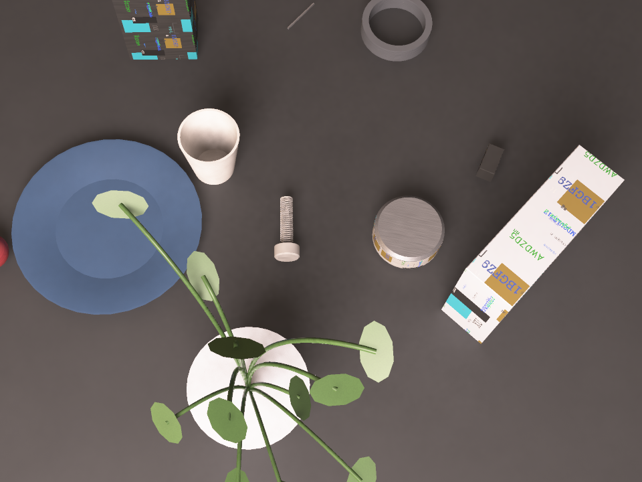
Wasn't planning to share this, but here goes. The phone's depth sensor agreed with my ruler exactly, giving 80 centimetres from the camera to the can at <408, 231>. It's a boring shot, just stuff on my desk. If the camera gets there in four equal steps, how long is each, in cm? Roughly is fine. 20 centimetres
